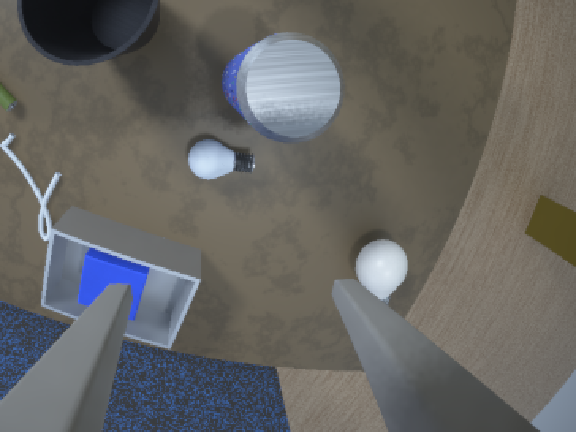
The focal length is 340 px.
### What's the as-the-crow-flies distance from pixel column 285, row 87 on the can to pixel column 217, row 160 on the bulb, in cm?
12.2 centimetres

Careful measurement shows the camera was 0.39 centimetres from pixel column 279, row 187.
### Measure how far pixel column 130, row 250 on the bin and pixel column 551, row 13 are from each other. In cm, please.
175 centimetres

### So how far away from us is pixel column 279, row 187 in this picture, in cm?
Roughly 30.8 centimetres. The 0.39 centimetres figure must have the wrong number or unit.

